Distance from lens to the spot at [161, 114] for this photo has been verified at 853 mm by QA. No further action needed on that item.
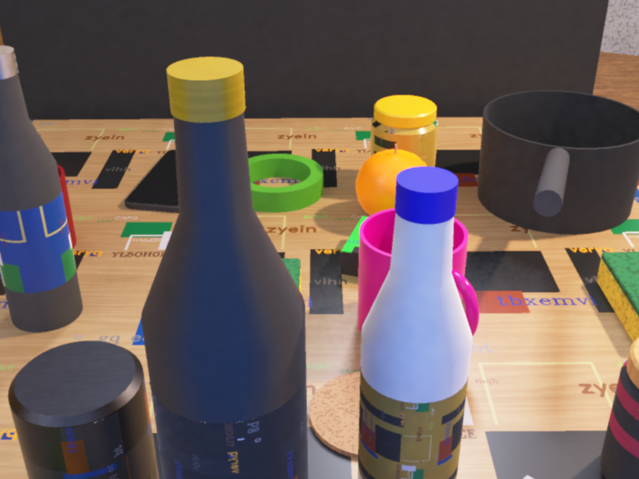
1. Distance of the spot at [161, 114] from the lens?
Depth: 853 mm.
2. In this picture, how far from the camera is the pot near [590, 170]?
Depth: 587 mm.
